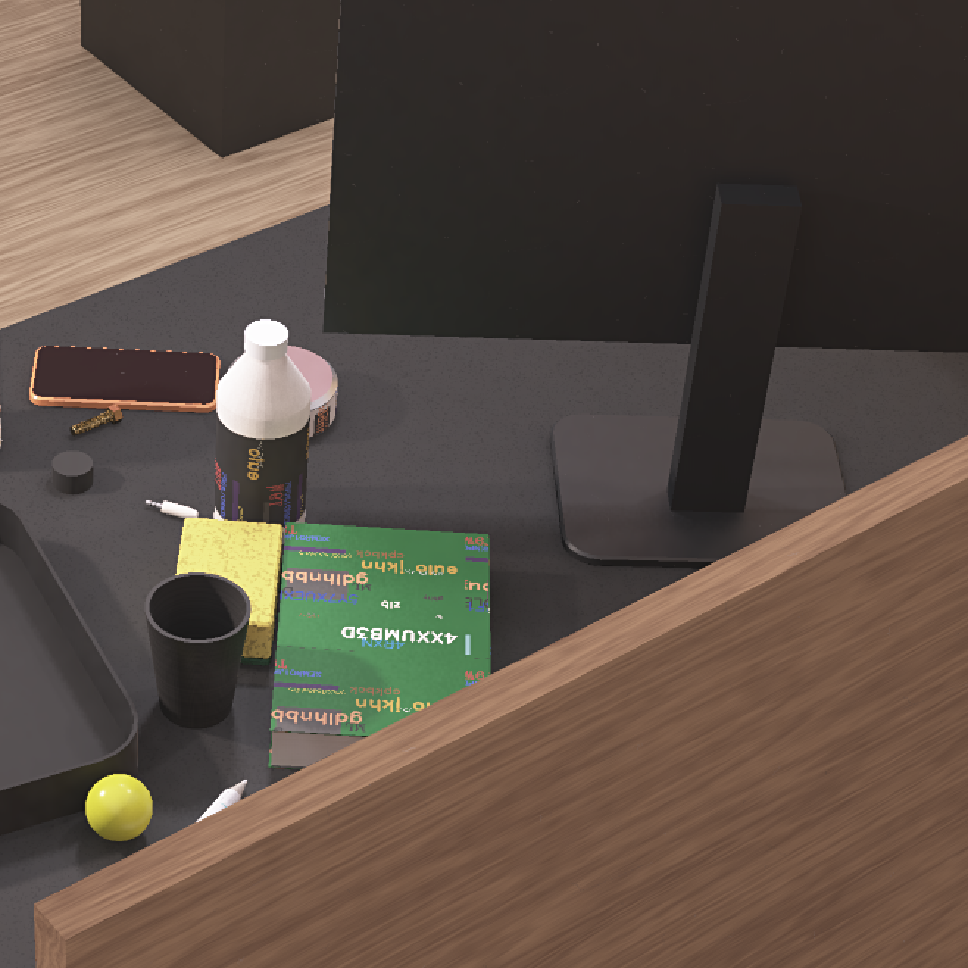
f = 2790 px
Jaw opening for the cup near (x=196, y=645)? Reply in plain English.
The width of the cup near (x=196, y=645) is 6 cm.
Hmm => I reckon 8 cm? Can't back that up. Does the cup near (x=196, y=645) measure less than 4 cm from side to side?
No
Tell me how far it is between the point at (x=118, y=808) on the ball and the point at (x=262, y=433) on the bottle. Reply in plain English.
The segment joining the point at (x=118, y=808) on the ball and the point at (x=262, y=433) on the bottle has a length of 32 cm.
